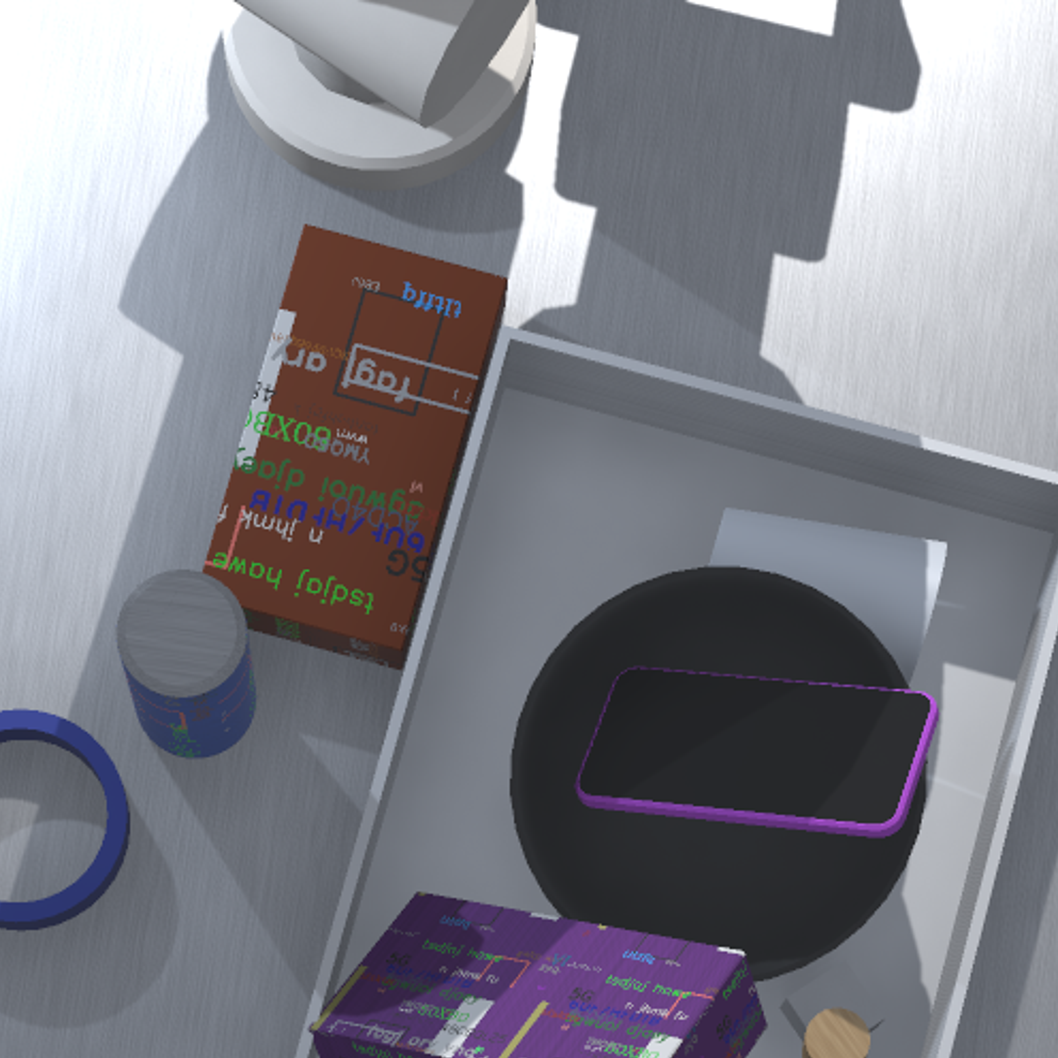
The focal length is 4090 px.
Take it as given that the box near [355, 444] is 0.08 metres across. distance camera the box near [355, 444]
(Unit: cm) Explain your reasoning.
Real span ≈ 8.0 cm (given)
Edge pixels: (248, 416), (455, 475)
Span in pixels = √((455 - 248)² + (475 - 416)²) = 215 px
Depth = focal length · real span / span in pixels = 4090 · 8.0 / 215 = 152.2 cm
